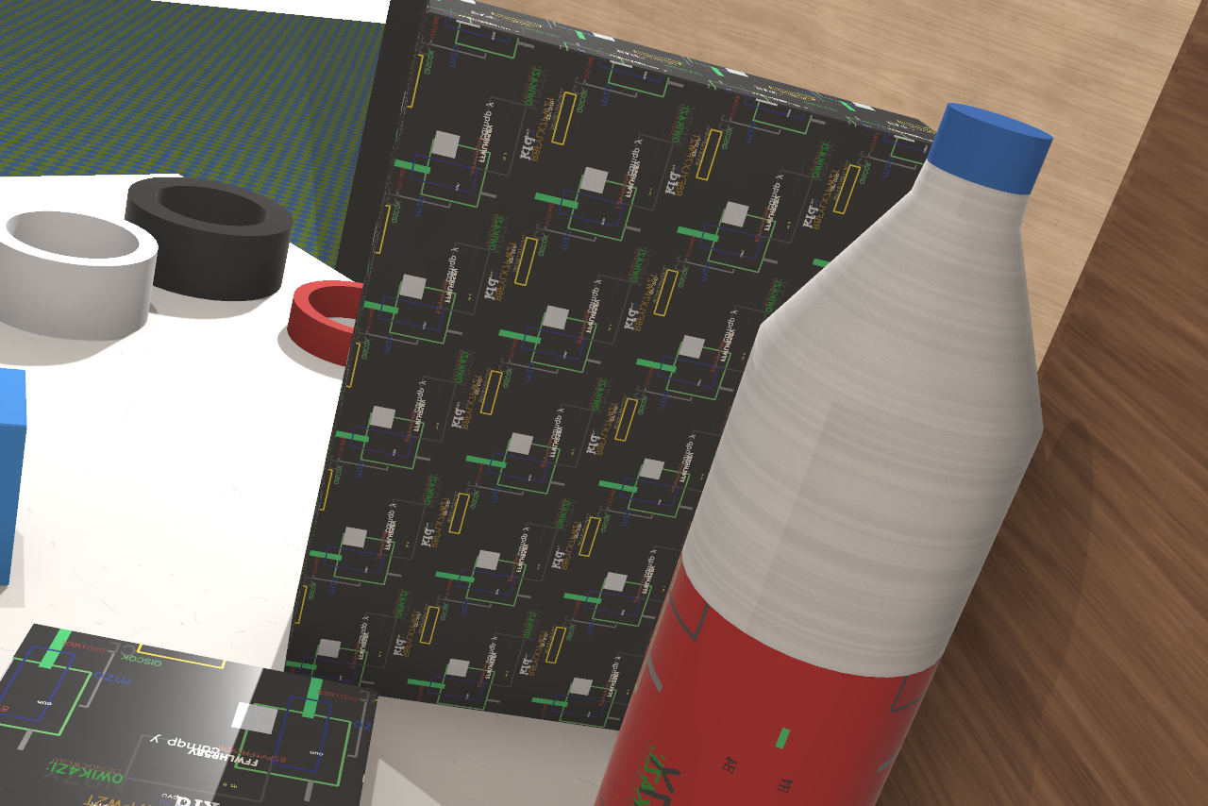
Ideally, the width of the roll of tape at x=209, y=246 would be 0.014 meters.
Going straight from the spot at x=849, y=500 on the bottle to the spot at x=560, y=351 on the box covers 0.171 meters.
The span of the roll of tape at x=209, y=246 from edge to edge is 0.096 meters.
